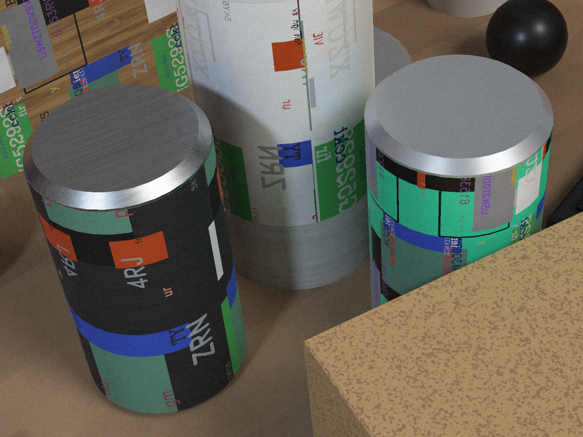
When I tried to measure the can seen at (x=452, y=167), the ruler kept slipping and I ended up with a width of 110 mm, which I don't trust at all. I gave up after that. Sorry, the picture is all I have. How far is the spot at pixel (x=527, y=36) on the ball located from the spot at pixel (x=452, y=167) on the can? ~218 mm.
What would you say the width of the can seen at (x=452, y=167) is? ~64 mm.
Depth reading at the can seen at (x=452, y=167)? ~366 mm.
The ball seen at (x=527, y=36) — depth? ~561 mm.
